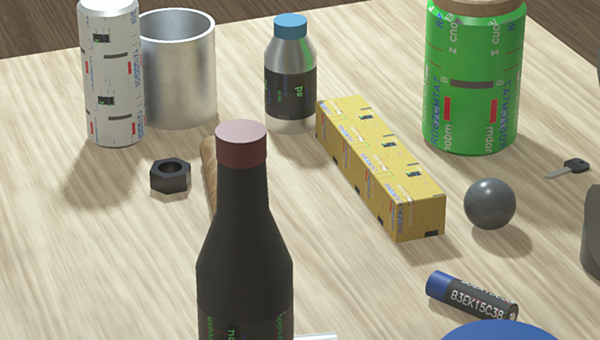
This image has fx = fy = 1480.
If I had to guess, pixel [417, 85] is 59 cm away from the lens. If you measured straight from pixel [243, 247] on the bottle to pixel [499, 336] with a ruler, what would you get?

15.9 cm

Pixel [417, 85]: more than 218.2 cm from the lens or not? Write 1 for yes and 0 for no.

0

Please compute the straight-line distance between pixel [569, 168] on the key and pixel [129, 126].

38.9 cm

